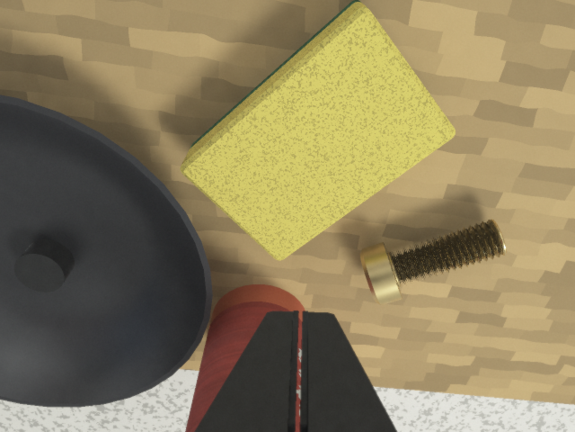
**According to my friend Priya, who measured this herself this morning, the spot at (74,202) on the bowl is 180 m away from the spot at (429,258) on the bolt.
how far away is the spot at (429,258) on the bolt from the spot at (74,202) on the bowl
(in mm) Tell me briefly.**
Roughly 180 millimetres. The 180 m figure must have the wrong number or unit.

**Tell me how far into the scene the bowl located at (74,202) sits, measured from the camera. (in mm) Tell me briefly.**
241 millimetres from the camera.

